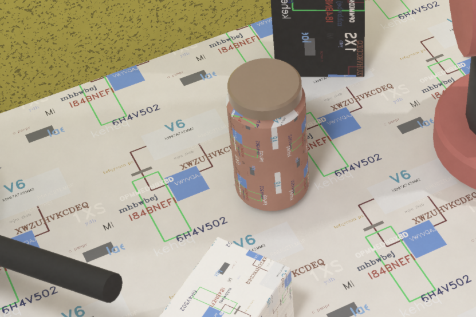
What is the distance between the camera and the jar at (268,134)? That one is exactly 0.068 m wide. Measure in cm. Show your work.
Physical span ≈ 6.8 cm (given)
Opposite edges: (230, 136), (306, 132)
Apparent span = sqrt((306 - 230)^2 + (136 - 132)^2) = 76 px
Focal length ≈ 1220 px
Distance = focal length * physical span / apparent span = 1220 * 6.8 / 76 = 109.2 cm
